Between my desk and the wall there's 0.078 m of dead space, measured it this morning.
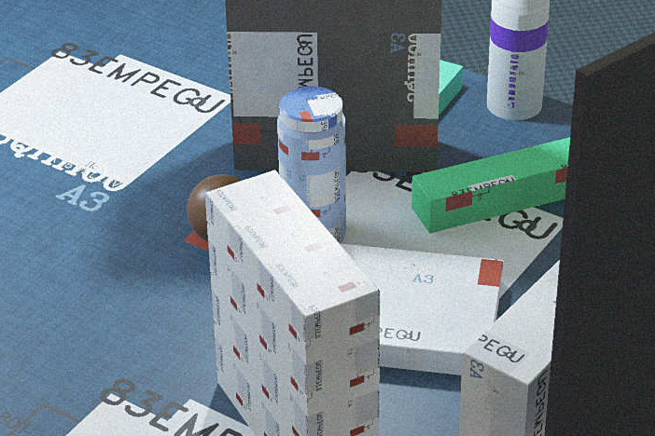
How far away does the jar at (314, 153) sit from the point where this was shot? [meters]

1.56

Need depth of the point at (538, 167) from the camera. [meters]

1.67

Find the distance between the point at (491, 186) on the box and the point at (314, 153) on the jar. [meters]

0.19

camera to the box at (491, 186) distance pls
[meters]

1.65

